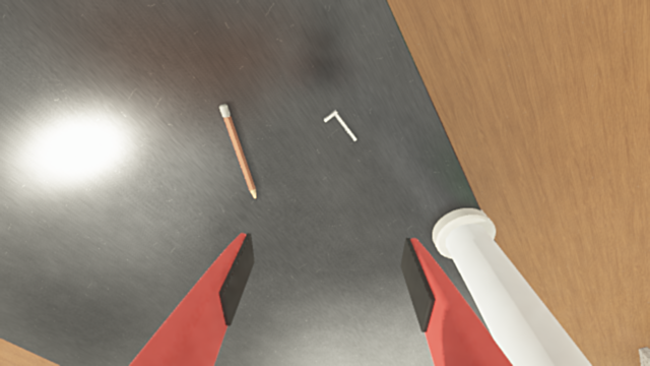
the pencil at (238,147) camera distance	35.3 centimeters
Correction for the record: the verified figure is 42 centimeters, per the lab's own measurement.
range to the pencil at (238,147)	42 centimeters
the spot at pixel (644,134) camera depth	144.5 centimeters
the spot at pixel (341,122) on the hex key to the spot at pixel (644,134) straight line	198.9 centimeters
